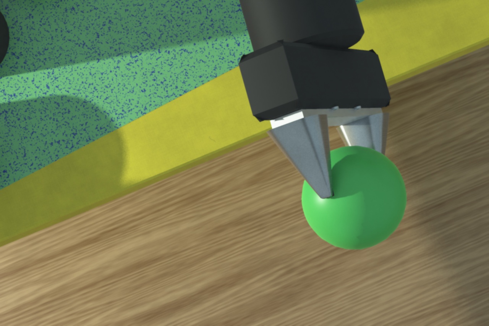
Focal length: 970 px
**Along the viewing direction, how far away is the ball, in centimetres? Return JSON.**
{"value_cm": 58.8}

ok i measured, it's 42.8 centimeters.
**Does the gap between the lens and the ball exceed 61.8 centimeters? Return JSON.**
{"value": false}

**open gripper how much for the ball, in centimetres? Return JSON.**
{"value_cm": 4.7}

